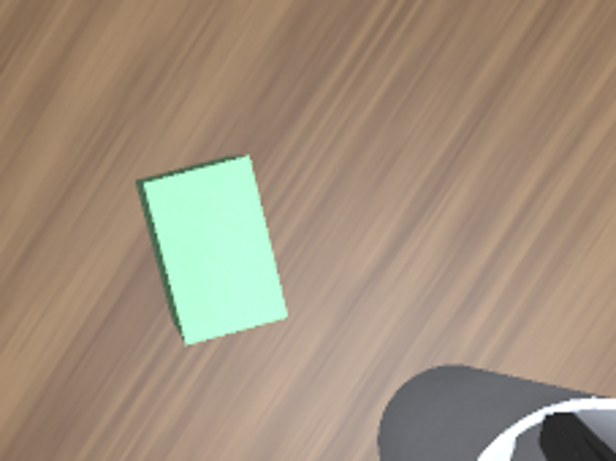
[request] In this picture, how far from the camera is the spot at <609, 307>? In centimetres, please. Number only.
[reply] 37.9
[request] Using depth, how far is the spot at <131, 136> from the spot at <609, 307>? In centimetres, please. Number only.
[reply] 19.1
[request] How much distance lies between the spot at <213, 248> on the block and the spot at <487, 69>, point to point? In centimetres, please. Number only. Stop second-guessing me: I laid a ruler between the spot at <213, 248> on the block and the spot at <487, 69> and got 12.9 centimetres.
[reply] 12.9
